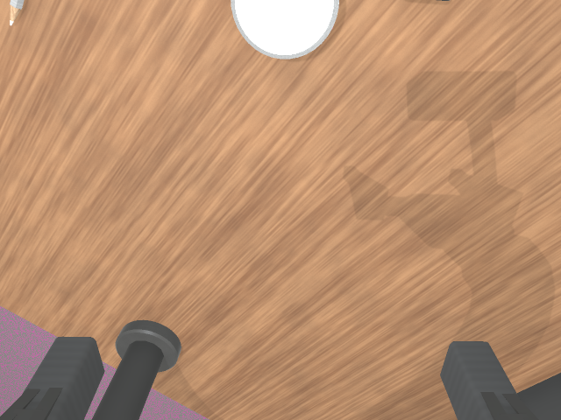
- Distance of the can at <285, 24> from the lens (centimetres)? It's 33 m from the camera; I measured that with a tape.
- About 33 cm, going by the photo. Is 33 m a typo?
